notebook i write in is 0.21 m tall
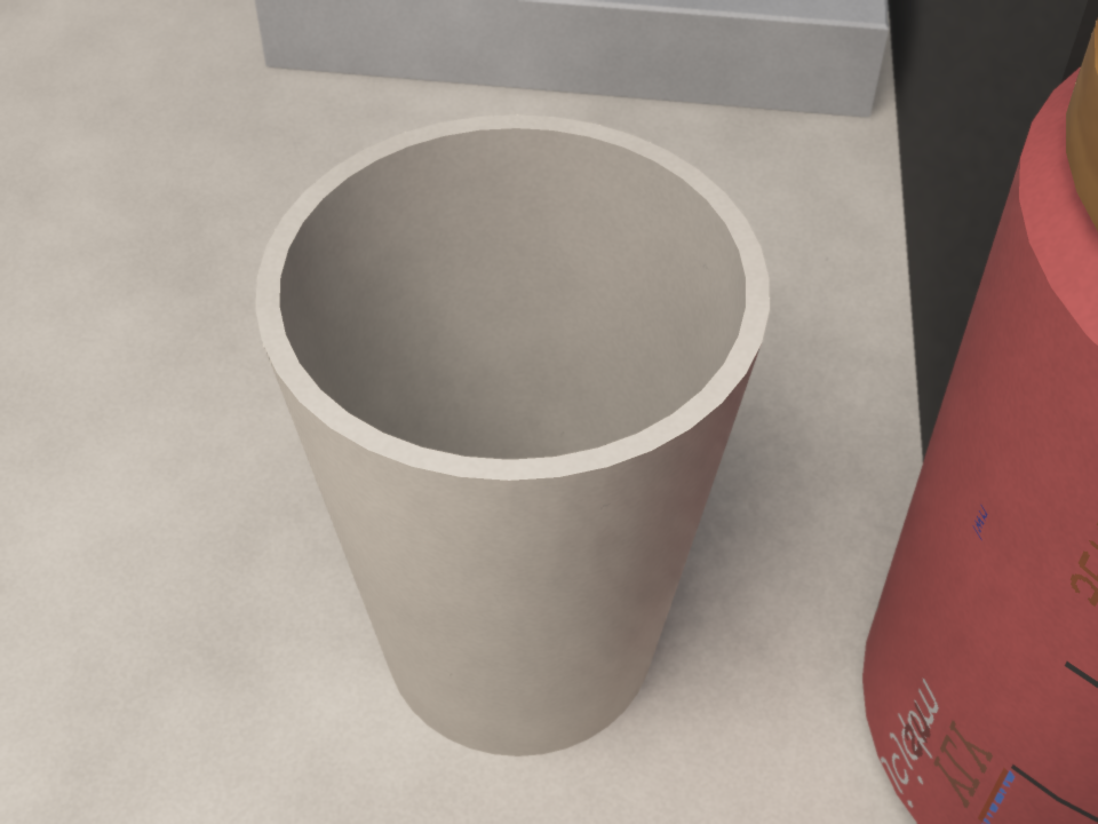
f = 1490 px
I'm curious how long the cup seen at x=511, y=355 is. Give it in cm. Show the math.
Depth ≈ 22.1 cm
Opposite edges: (444, 122), (652, 657)
Span in pixels = √((652 − 444)² + (657 − 122)²) = 574 px
Real span = depth × span in pixels / focal length = 22.1 × 574 / 1490 = 8.5 cm
